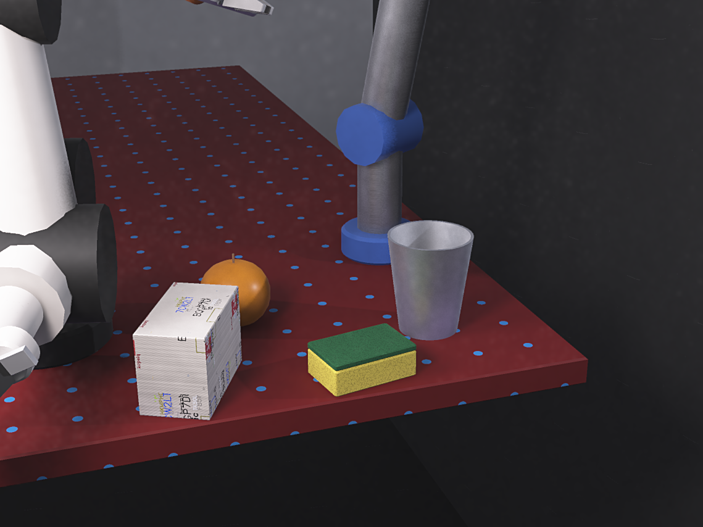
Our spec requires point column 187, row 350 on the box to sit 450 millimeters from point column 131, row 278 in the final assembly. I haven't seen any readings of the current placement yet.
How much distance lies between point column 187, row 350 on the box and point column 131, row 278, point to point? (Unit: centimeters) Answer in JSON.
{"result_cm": 35.6}

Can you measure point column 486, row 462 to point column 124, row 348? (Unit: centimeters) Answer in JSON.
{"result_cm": 124.5}

